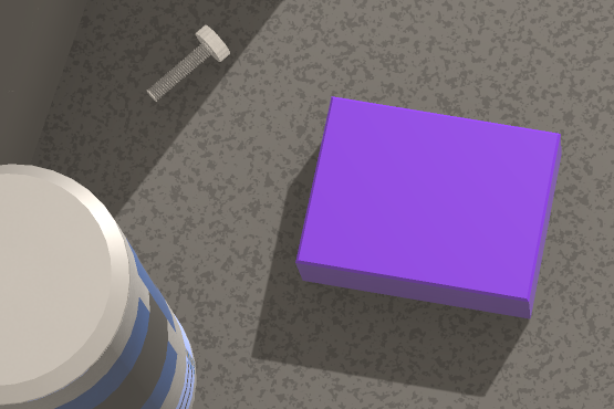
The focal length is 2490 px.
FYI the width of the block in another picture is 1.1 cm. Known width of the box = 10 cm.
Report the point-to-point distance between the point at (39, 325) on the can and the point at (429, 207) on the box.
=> About 20.8 cm.
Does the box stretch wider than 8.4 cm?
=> Yes.
